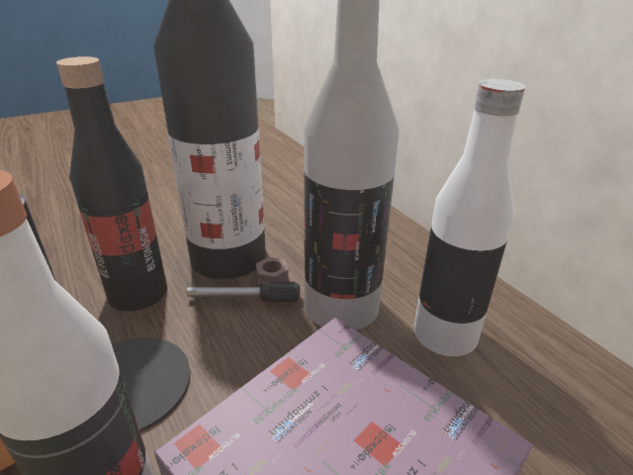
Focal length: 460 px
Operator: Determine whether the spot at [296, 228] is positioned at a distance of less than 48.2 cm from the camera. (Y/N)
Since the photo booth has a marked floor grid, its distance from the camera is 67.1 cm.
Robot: N.
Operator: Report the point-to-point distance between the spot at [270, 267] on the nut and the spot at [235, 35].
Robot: 26.9 cm.
